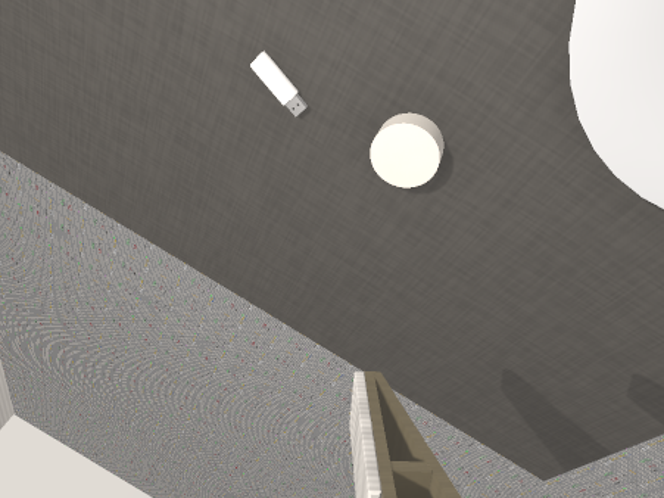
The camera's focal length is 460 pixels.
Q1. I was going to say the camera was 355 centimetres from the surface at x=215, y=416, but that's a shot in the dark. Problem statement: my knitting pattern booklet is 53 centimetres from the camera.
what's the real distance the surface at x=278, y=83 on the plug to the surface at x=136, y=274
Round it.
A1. The surface at x=278, y=83 on the plug and the surface at x=136, y=274 are 198 centimetres apart.

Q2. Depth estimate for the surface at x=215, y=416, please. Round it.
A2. Relative to the camera, the surface at x=215, y=416 sits at a depth of 267 centimetres.

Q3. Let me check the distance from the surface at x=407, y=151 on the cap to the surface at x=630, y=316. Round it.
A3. As the crow flies, the surface at x=407, y=151 on the cap to the surface at x=630, y=316 is 22 centimetres.

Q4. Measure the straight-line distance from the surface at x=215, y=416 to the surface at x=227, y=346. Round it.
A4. Straight-line distance, the surface at x=215, y=416 to the surface at x=227, y=346: 71 centimetres.

